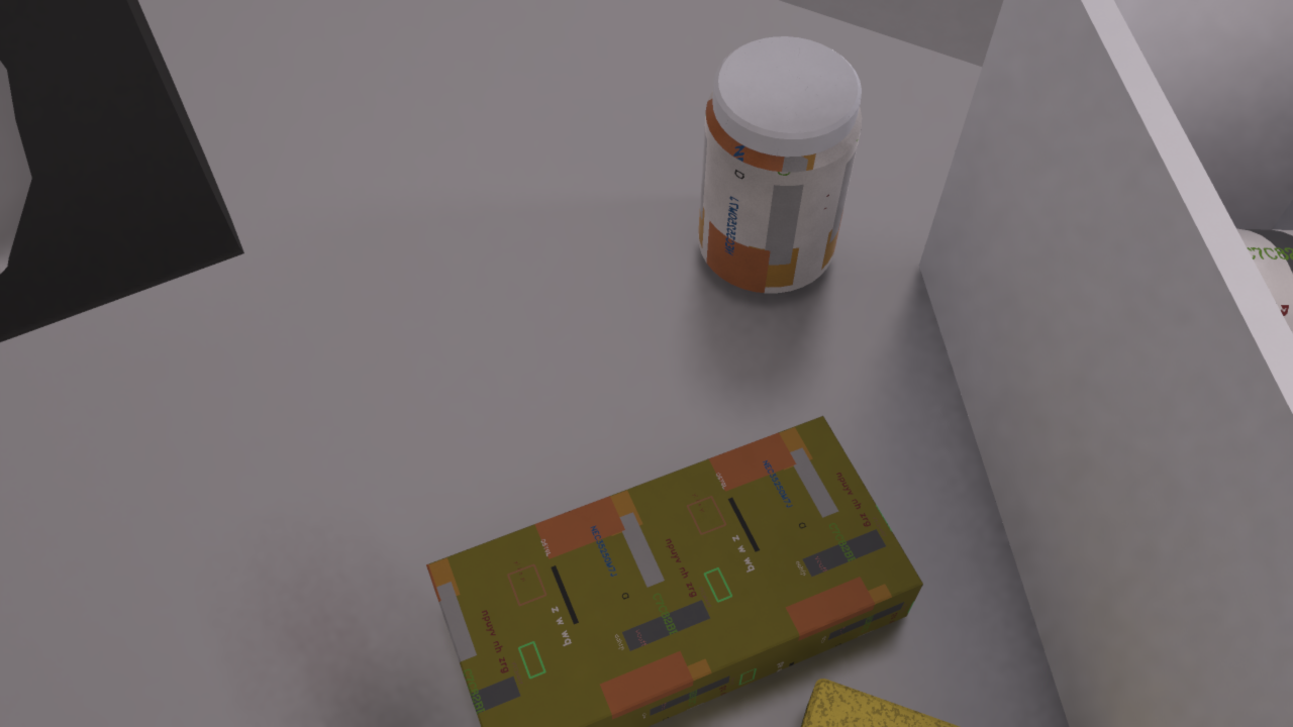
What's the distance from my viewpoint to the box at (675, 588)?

0.476 m

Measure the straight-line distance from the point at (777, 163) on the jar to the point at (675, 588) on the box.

0.199 m

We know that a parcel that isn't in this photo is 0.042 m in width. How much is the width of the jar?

0.071 m

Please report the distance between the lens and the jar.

0.525 m

